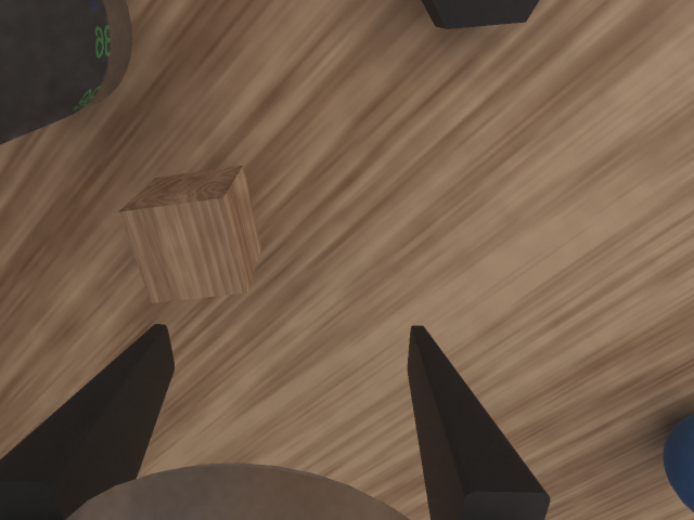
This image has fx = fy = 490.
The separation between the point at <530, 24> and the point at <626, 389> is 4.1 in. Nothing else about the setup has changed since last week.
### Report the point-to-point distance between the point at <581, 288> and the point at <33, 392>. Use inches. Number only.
6.3

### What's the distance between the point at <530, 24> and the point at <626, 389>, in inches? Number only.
4.1

